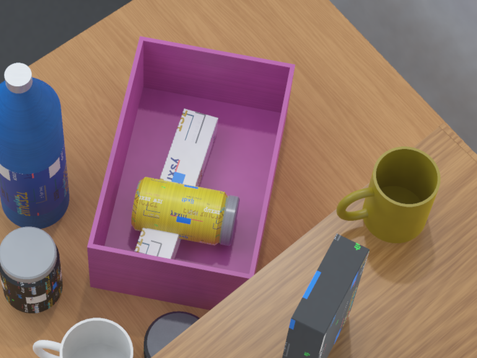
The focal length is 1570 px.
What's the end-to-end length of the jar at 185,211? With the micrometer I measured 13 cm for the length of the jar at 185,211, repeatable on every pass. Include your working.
True size ~ 13.0 cm, as given
No estimate is needed, so the answer is 13.0 cm.
